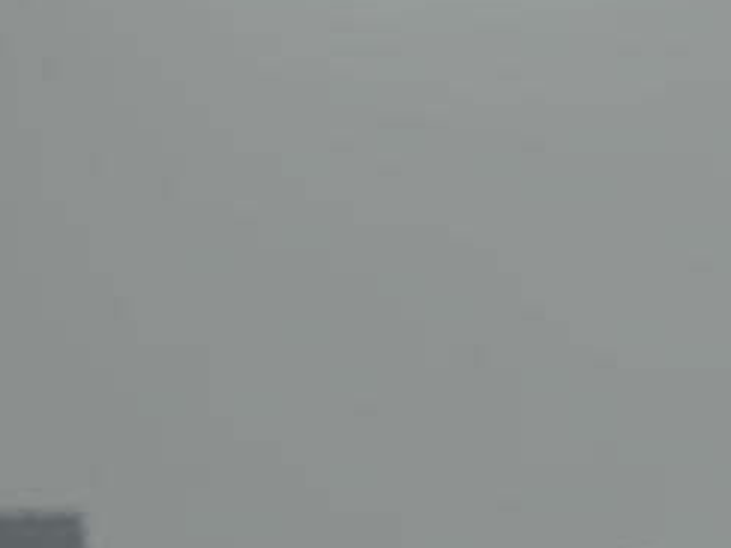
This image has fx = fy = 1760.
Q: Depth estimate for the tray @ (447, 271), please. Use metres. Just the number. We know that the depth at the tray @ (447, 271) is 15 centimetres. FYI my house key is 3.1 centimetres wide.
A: 0.15
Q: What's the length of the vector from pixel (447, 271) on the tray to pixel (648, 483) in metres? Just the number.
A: 0.029
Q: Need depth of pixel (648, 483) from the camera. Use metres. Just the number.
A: 0.16
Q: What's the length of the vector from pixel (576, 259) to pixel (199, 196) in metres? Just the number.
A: 0.032
